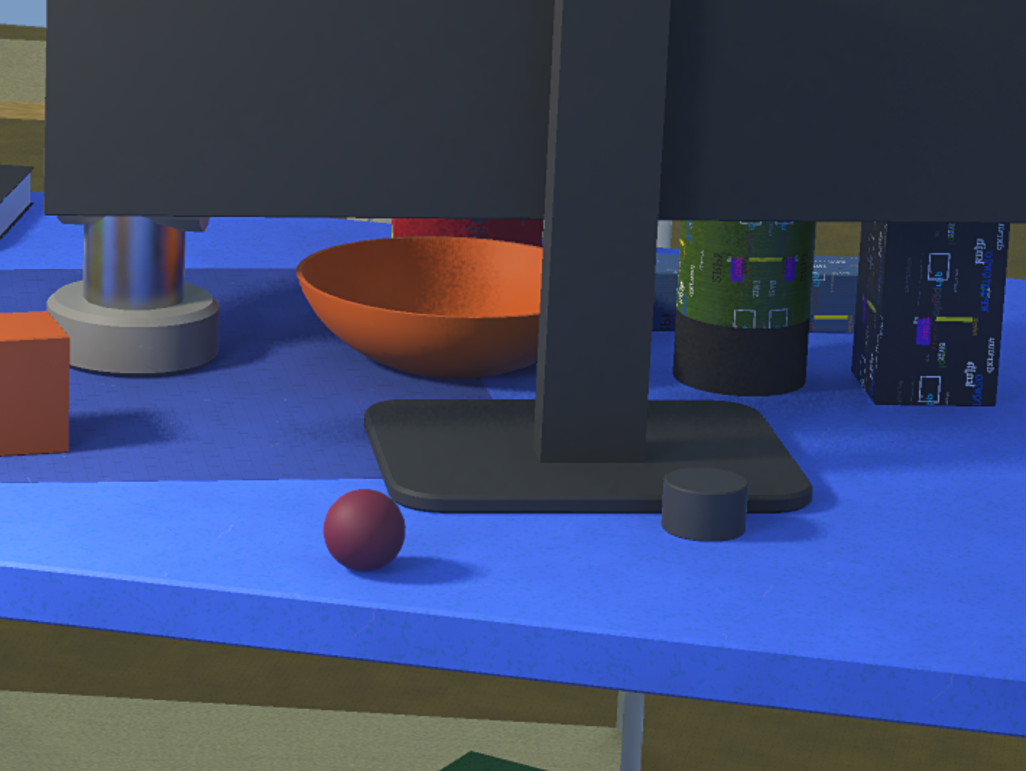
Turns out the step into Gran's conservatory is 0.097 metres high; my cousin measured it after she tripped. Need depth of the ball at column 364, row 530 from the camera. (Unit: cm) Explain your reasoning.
Real span ≈ 3.9 cm
Edge pixels: (324, 530), (405, 530)
Span in pixels = 405 − 324 = 81 px
Focal length ≈ 3750 px
Depth = focal length × real span ÷ span in pixels = 3750 × 3.9 ÷ 81 = 180.6 cm
